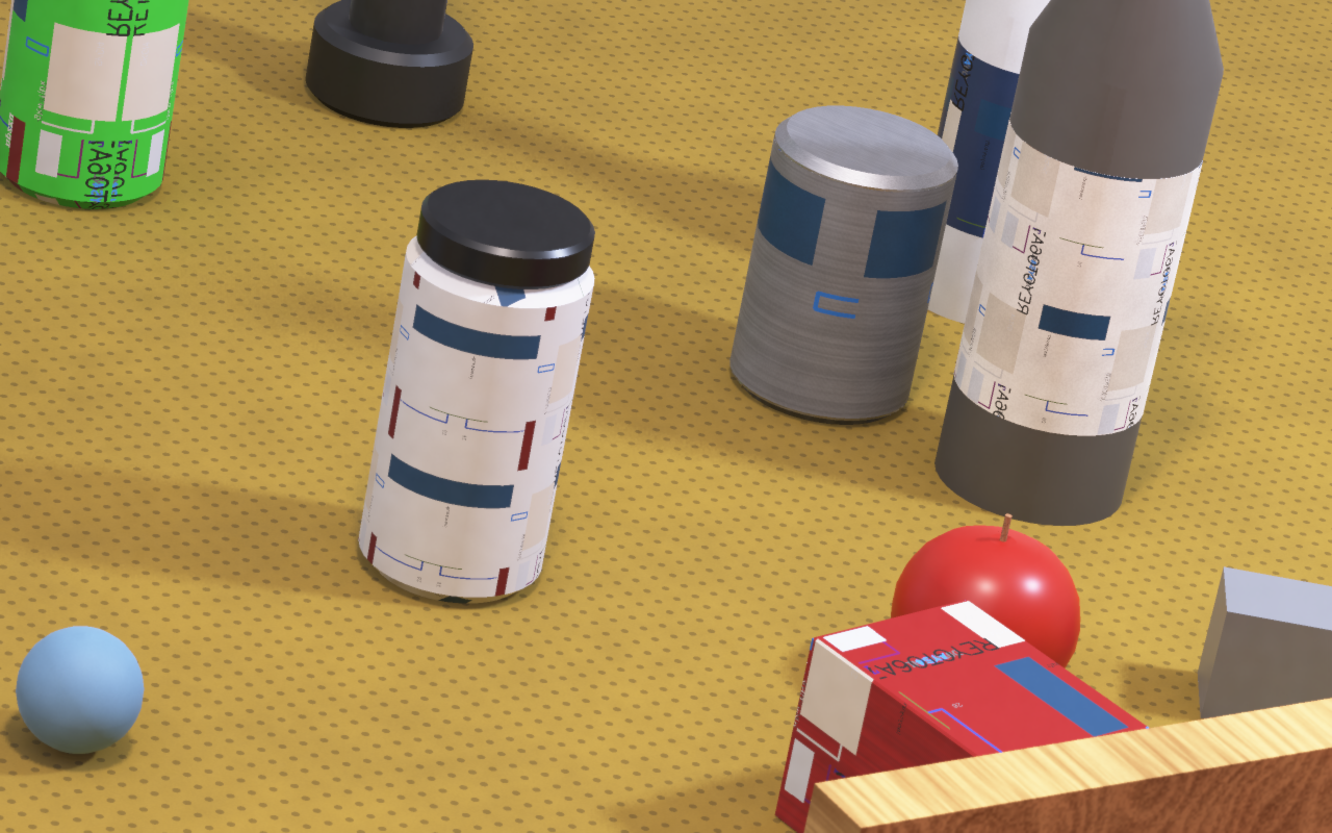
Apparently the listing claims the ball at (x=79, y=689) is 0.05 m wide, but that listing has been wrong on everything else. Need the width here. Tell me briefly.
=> The physical width of the ball at (x=79, y=689) comes out to 0.04 m.
